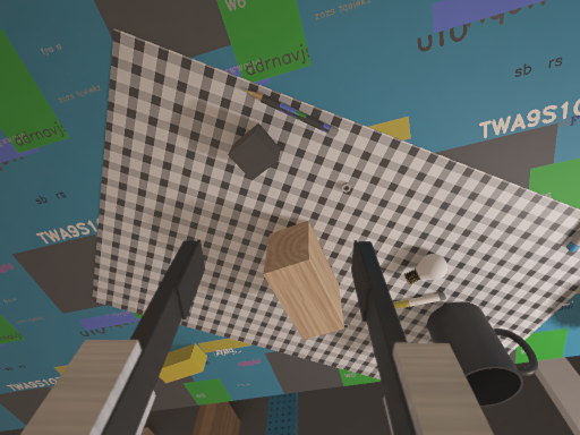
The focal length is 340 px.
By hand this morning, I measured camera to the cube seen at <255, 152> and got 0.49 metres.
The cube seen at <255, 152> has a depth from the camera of 0.49 metres.
